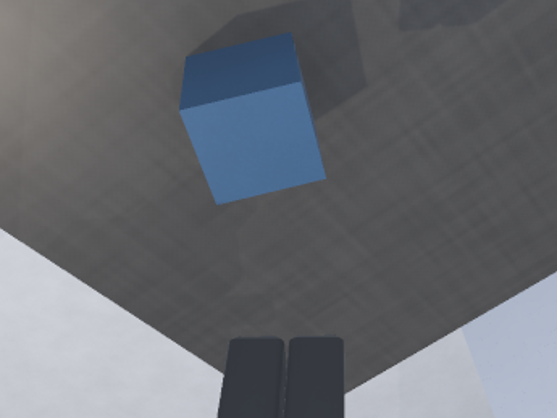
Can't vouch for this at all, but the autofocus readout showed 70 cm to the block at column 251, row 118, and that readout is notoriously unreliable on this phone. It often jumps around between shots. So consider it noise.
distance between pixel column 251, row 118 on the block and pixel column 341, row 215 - 7 cm
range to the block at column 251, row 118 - 15 cm
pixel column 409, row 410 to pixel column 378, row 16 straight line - 127 cm
